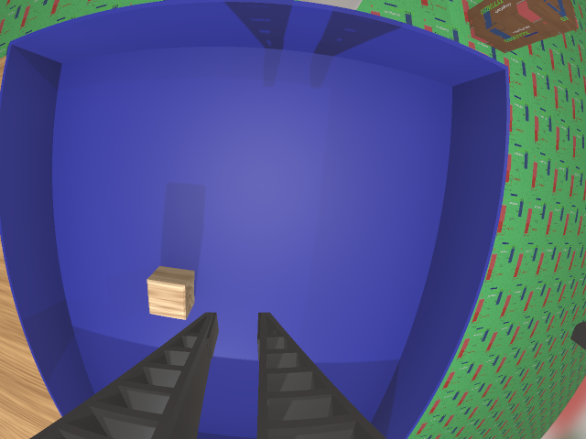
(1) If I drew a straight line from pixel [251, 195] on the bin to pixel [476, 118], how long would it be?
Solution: Approximately 13.5 centimeters.
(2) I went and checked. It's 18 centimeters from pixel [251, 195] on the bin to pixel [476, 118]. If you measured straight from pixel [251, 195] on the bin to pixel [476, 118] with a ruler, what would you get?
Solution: No need to estimate: it's 18 centimeters.
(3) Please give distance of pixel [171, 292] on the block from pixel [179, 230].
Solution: I get 4.8 centimeters.
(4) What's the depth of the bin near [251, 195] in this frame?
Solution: The camera is 19.8 centimeters from the bin near [251, 195].
